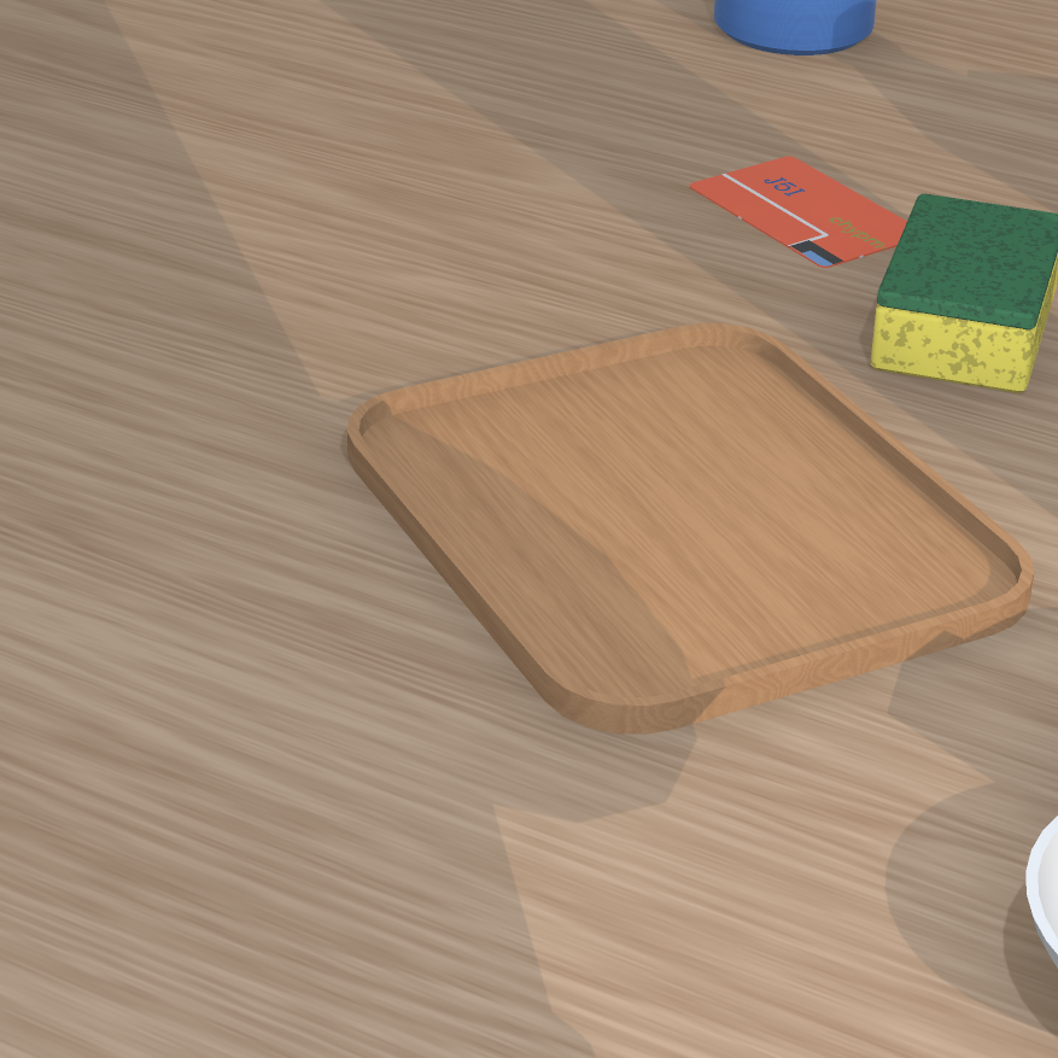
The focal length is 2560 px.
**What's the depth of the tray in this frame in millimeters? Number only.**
809

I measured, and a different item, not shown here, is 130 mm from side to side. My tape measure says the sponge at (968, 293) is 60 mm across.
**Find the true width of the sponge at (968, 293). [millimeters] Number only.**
60

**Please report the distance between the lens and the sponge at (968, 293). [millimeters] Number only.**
886

